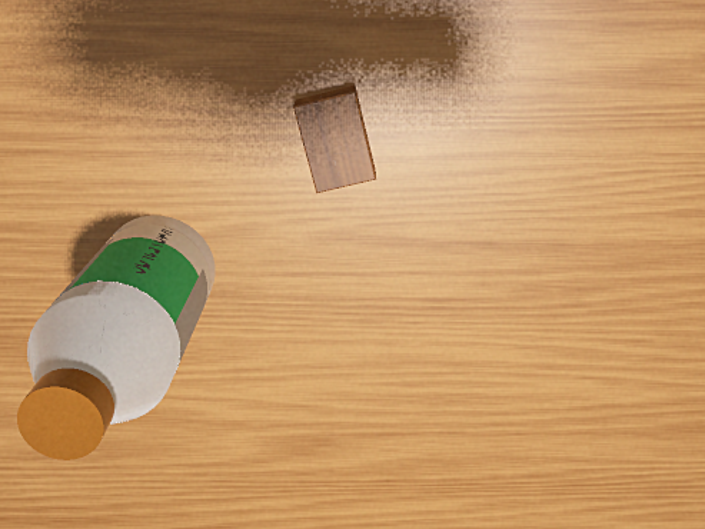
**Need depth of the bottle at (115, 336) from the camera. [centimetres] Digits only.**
28.7

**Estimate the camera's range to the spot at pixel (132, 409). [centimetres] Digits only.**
29.6

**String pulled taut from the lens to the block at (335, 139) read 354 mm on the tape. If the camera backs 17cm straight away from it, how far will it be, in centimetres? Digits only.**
52.4

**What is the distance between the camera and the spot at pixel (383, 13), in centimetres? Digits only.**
35.3

